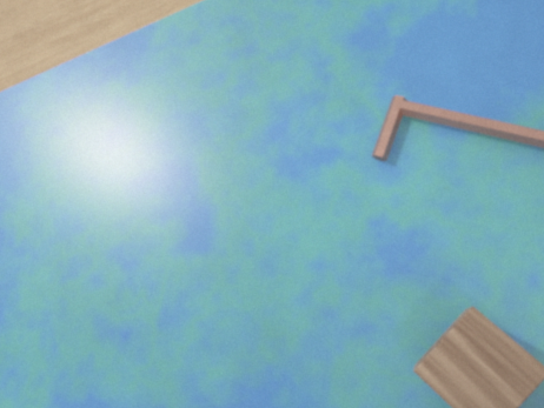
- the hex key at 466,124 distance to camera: 22 centimeters
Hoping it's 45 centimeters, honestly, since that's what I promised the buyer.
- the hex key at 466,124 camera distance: 22 centimeters
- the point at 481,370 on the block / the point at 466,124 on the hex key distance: 10.8 centimeters
